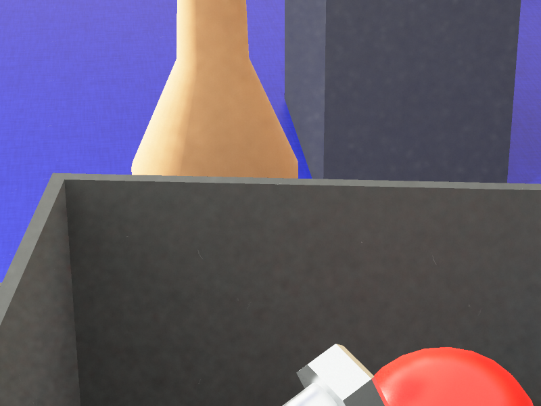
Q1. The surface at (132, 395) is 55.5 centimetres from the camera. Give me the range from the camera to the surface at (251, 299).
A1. 53.3 centimetres.

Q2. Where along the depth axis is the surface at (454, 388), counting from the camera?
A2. 43.8 centimetres.

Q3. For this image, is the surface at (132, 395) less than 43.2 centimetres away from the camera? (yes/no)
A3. No.

